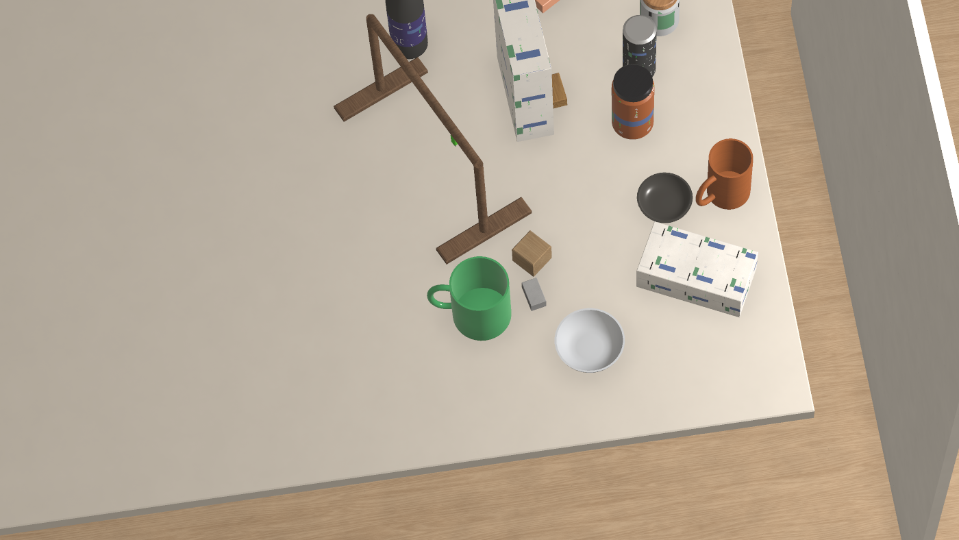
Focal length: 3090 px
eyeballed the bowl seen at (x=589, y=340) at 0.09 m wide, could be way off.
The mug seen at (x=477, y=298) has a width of 0.12 m.
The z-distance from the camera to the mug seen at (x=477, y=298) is 4.8 m.
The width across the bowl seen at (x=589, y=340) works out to 0.11 m.
